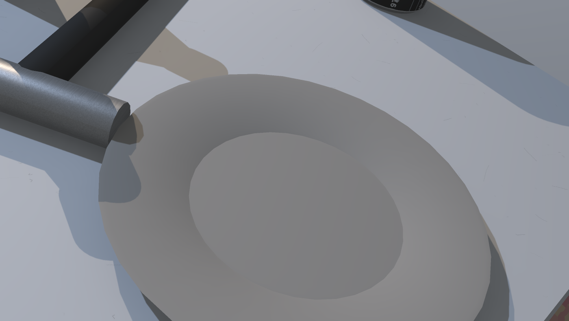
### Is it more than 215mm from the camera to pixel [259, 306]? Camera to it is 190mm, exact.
No

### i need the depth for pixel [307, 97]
281mm

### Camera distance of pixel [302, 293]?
203mm

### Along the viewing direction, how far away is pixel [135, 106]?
259mm

